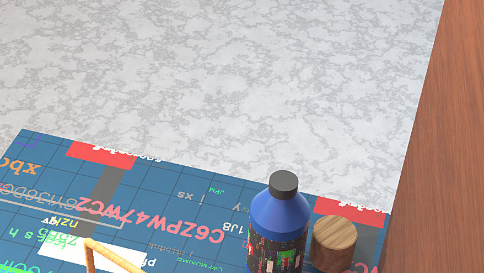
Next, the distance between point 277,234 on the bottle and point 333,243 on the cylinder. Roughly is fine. 9 centimeters
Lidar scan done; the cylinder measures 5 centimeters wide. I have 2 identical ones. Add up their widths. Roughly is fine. That would be 10 centimeters.
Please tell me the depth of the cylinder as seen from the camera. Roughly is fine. It's 96 centimeters away.
